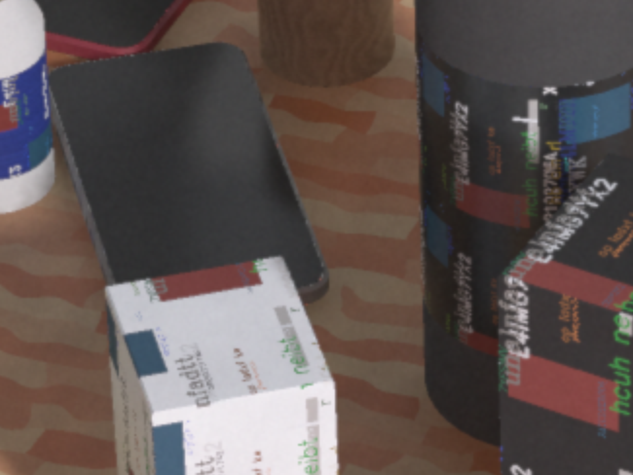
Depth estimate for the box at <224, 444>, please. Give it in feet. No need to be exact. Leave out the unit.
6
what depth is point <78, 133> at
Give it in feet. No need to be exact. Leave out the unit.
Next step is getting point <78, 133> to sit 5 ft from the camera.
7
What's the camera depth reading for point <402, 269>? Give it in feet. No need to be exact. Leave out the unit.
7
